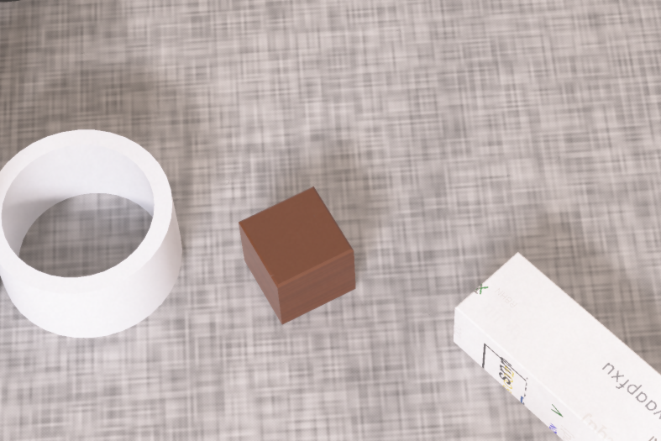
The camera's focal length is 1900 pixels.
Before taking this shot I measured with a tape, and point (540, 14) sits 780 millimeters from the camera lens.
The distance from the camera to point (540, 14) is 780 millimeters.
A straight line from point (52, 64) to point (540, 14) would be 201 millimeters long.
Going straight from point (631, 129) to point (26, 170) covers 236 millimeters.
